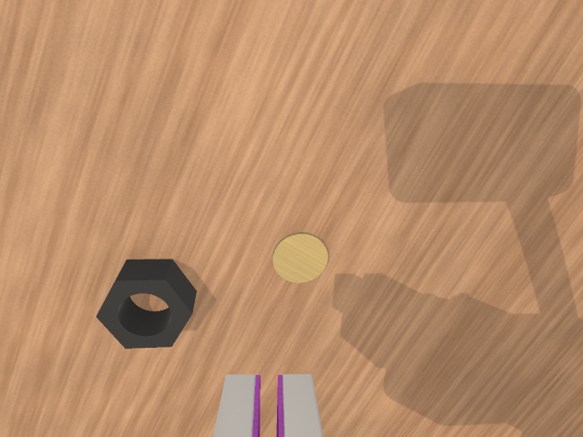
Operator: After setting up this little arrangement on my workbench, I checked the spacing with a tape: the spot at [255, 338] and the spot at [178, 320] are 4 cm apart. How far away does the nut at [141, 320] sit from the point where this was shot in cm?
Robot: 16.9
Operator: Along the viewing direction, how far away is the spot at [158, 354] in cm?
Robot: 18.6
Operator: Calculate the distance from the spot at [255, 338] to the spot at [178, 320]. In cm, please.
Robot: 4
